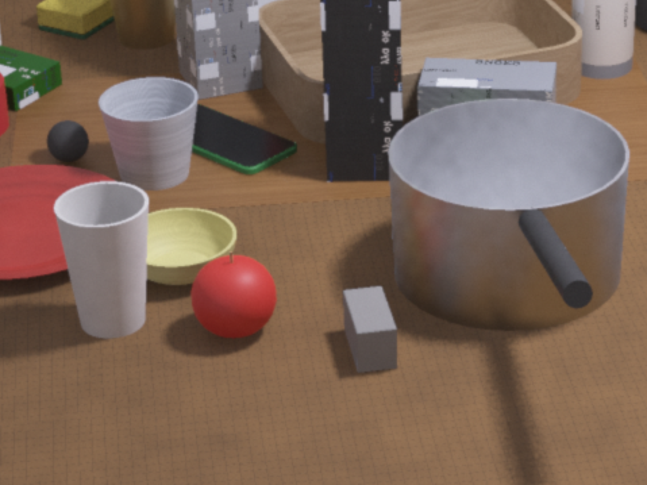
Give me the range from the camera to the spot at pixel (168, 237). 6.1 feet
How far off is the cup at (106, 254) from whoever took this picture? 5.5 feet
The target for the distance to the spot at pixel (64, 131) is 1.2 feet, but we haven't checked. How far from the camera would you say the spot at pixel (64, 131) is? 6.5 feet
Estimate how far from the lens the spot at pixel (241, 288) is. 5.6 feet
